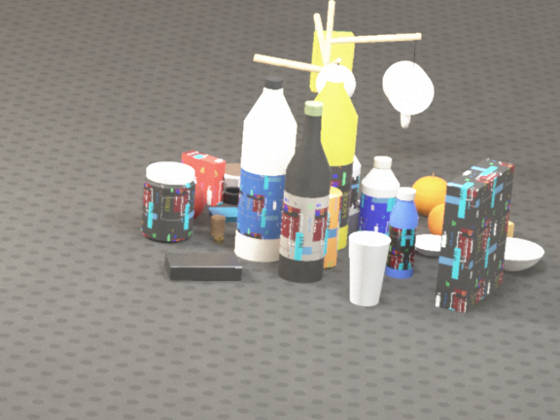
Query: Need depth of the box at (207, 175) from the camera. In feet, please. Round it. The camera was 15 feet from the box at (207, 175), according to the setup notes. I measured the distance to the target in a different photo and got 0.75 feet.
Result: The camera is 15 feet from the box at (207, 175).
